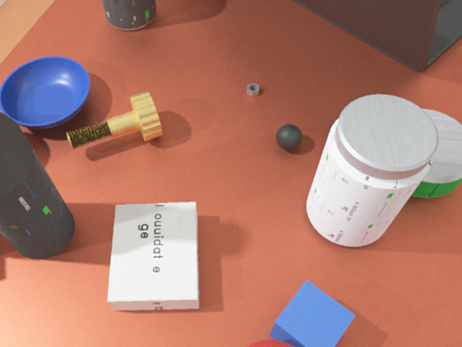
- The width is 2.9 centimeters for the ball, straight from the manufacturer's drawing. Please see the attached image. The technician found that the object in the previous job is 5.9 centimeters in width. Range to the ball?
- 51.9 centimeters.
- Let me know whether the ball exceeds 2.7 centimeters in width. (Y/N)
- Y.
